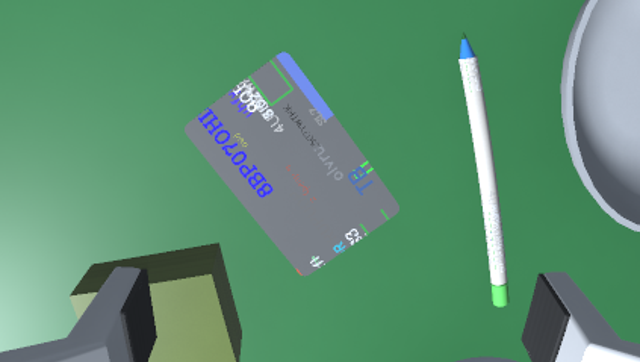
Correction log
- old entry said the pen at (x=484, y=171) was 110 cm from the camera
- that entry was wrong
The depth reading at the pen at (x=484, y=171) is 23 cm.
